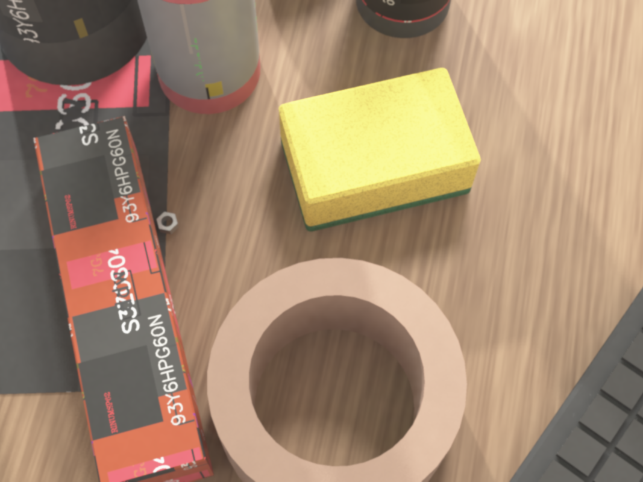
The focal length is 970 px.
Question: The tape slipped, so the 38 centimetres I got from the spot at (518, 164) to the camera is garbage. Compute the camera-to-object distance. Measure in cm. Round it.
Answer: 52

